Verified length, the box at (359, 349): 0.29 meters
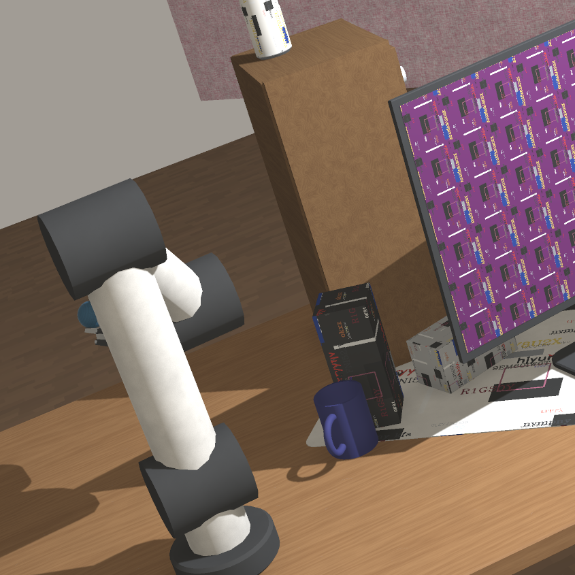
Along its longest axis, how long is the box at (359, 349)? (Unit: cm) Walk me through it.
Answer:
Physical span = 29.0 cm (as stated)
There's nothing to calculate: the length is 29.0 cm.
